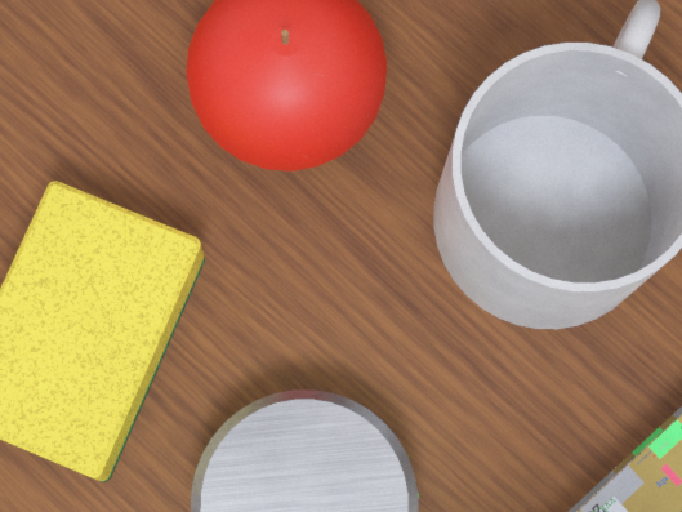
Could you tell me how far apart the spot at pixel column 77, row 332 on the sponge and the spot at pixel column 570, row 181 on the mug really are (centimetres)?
It comes to 20.7 cm.
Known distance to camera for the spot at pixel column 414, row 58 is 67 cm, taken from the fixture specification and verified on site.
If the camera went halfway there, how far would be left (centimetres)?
That comes to 33.5 cm.
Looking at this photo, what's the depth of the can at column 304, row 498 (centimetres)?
The camera is 60 cm from the can at column 304, row 498.
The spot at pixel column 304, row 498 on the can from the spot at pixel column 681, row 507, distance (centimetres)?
I get 14 cm.
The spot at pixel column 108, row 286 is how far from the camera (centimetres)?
That's 61.6 cm.
